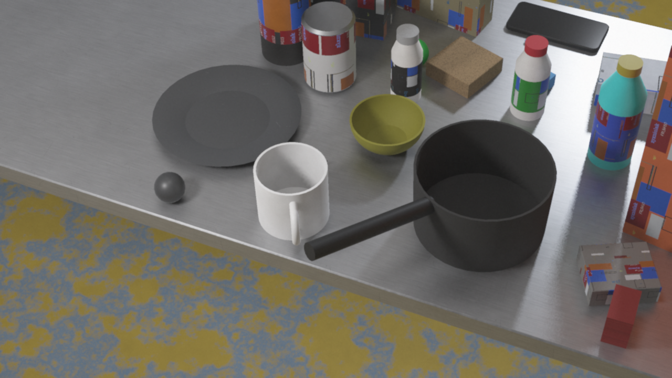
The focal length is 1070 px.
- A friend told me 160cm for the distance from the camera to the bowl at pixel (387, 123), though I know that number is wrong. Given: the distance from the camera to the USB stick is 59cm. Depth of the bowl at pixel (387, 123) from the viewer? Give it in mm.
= 1458
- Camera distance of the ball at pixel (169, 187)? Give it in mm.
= 1346
